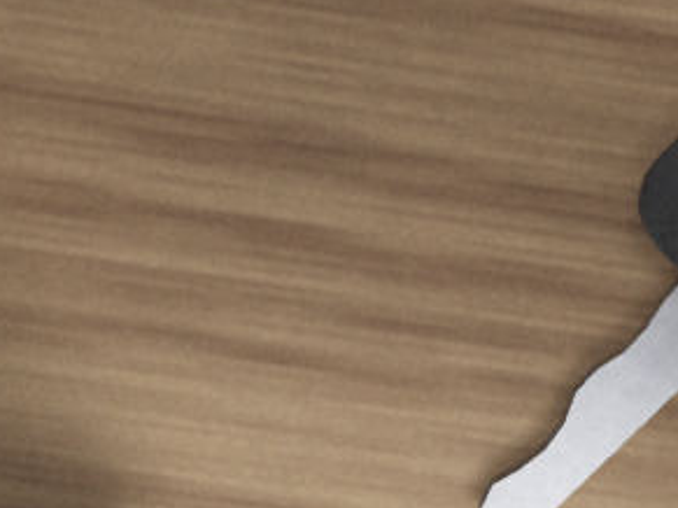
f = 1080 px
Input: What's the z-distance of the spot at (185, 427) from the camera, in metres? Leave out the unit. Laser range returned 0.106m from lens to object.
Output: 0.106
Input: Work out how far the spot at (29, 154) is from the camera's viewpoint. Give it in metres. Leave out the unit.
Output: 0.103
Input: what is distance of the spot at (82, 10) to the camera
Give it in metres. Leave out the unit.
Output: 0.101
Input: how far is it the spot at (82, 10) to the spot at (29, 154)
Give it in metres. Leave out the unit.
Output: 0.014
